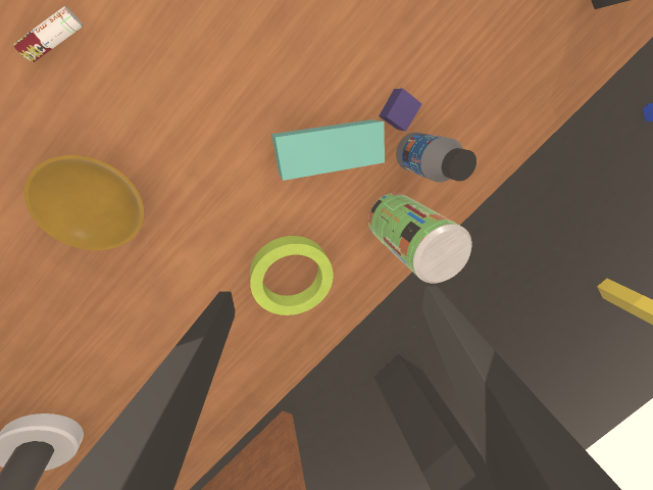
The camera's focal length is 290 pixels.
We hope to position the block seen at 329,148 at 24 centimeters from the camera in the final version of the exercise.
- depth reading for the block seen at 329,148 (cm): 30.2
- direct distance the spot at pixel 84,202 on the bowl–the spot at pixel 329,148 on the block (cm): 24.9
